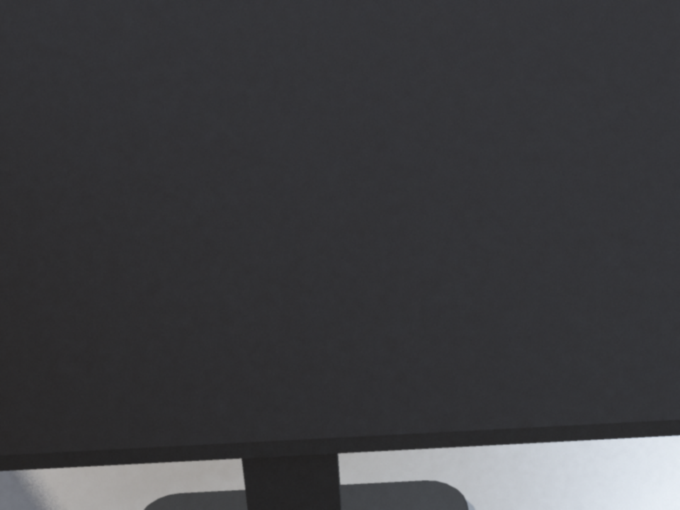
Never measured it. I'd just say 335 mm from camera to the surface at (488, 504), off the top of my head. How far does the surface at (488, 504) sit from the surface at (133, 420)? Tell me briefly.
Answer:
Roughly 255 mm.
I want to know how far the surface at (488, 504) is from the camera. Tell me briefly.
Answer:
Approximately 632 mm.
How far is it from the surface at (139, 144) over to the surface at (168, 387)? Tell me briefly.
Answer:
137 mm
